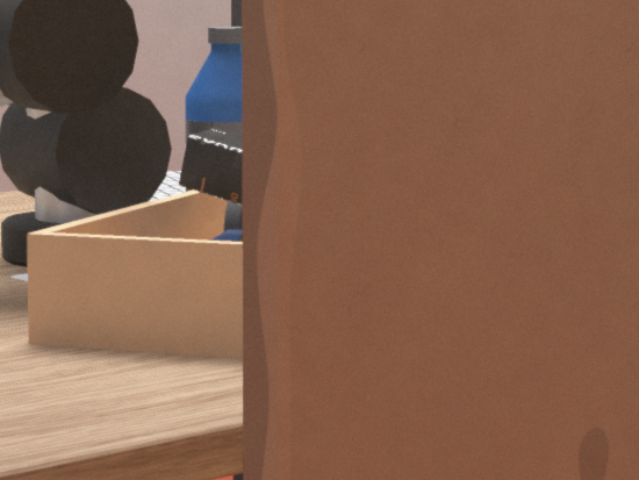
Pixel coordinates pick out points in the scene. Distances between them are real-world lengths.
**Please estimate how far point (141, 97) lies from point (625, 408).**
Roughly 930 mm in a straight line.

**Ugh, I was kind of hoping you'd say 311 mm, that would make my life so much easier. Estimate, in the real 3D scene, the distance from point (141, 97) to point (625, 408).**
Looks like 930 mm.

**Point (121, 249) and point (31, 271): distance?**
Looks like 68 mm.

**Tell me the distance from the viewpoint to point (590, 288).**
1181 mm, roughly.

